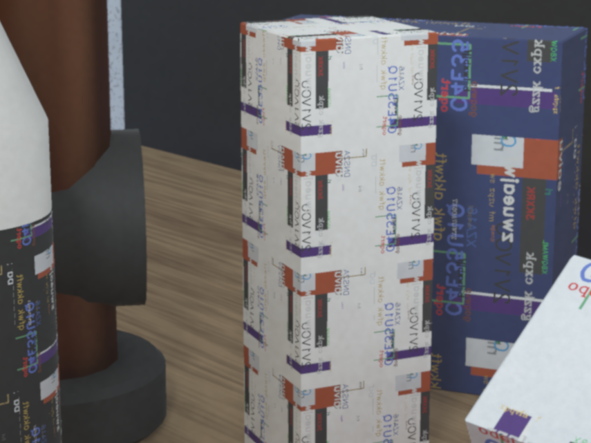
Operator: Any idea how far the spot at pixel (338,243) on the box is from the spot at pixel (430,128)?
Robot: 7 cm
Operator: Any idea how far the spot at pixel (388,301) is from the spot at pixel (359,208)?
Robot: 5 cm
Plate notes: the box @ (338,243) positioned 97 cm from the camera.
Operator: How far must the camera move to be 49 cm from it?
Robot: 48 cm
